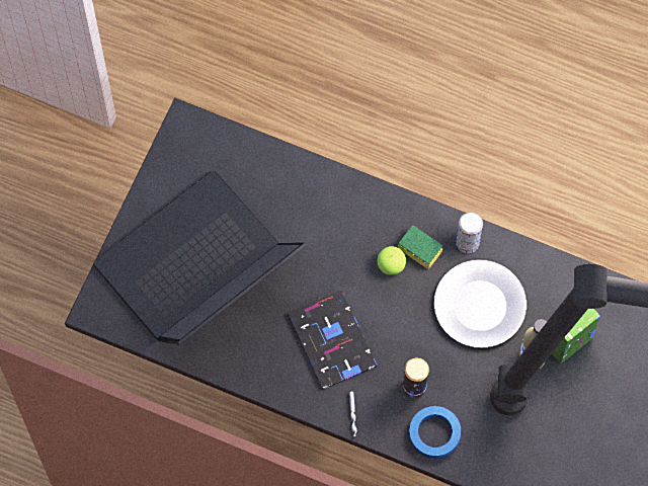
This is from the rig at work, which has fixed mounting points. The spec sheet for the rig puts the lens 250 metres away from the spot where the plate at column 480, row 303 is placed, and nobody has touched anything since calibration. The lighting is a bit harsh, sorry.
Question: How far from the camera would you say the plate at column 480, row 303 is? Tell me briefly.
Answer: 250 metres can't be right. It looks like about 5.37 metres.

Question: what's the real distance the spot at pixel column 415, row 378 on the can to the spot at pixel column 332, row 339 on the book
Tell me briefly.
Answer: Somewhere around 0.25 metres.

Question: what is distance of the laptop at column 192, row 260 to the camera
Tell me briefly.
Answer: Maybe 5.39 metres.

